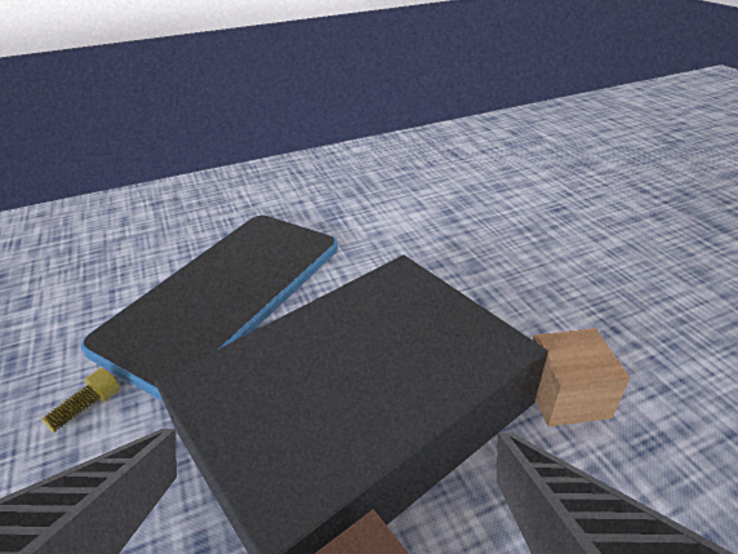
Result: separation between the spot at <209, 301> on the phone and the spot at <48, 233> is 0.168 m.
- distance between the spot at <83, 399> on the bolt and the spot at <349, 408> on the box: 0.133 m.
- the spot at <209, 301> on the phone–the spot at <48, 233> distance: 0.168 m.
